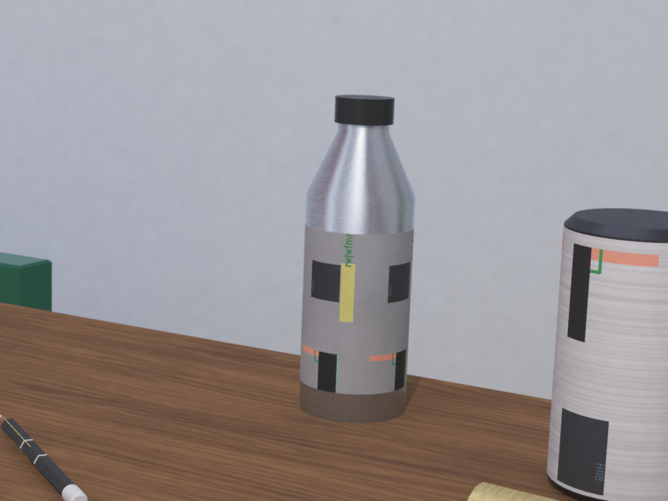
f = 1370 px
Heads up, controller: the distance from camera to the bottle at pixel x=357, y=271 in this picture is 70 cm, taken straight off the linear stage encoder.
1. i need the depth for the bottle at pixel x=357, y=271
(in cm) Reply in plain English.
70 cm, going by the figure you gave.
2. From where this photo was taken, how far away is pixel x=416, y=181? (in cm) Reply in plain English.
The camera is 327 cm from pixel x=416, y=181.
